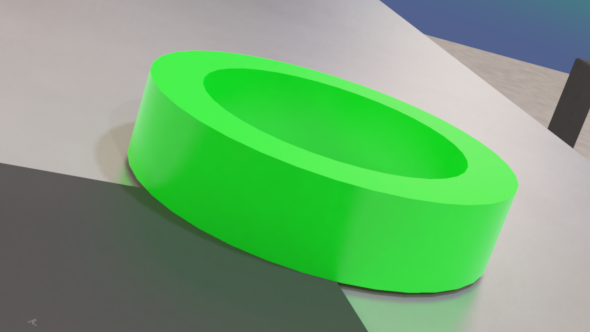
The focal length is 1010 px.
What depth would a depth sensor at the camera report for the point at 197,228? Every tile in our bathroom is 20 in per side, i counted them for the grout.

9.4 in

